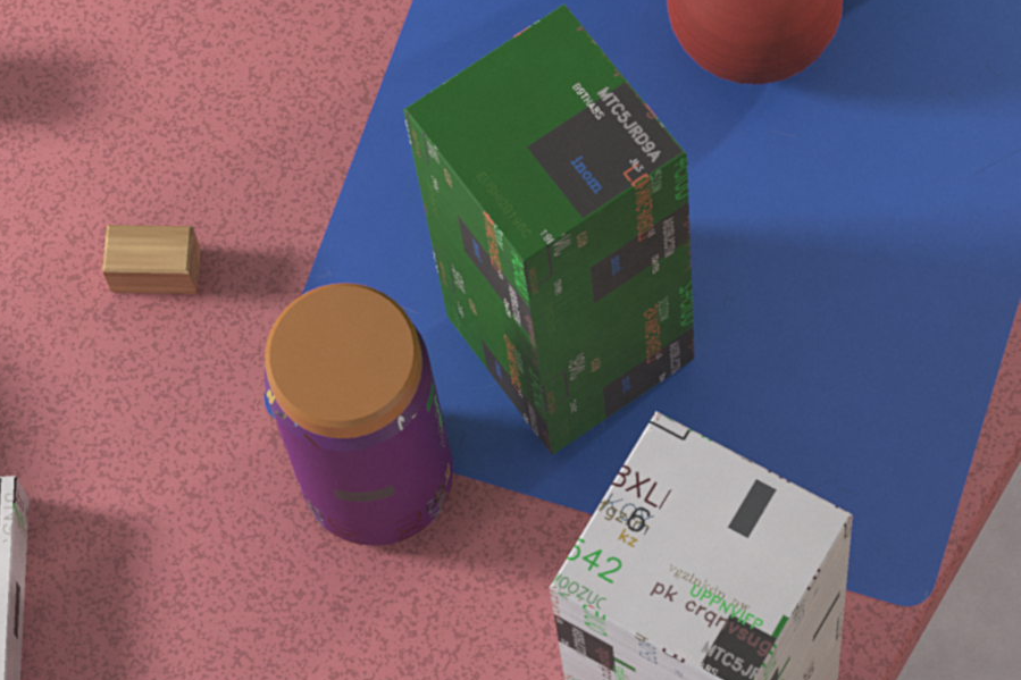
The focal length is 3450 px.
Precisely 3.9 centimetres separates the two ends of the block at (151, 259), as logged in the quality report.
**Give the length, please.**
3.9 centimetres.

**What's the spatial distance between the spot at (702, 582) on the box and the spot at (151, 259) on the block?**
34.2 centimetres.

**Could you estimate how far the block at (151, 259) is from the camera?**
140.2 centimetres.

